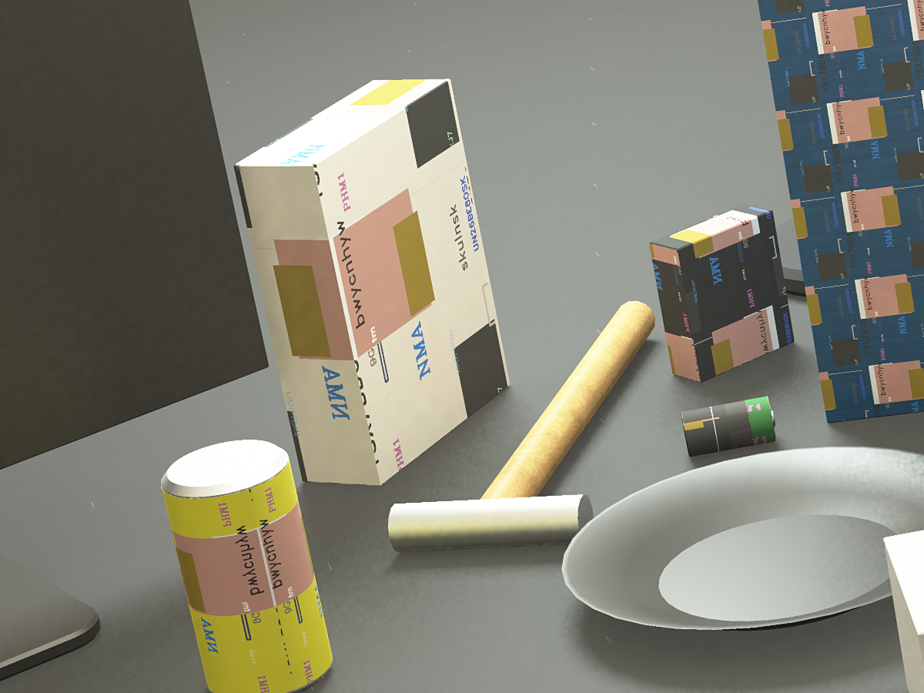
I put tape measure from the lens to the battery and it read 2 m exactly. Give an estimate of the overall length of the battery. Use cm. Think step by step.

Depth ≈ 200.0 cm (your figure)
Edges: (684, 434), (773, 418)
Size in pixels = sqrt((773 - 684)^2 + (434 - 418)^2) = 90 px
Focal length ≈ 3580 px
Physical size = depth * size in pixels / focal length = 200.0 * 90 / 3580 = 5.0 cm
